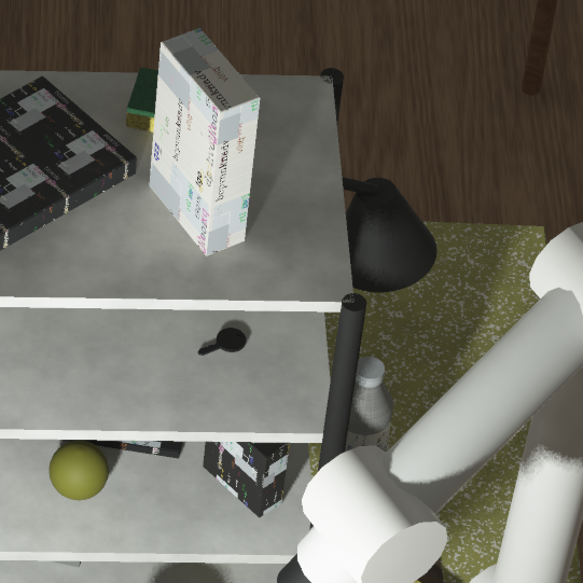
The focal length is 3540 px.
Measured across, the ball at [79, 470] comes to 0.06 m.
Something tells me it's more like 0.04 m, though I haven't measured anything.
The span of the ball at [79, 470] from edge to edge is 0.06 m.
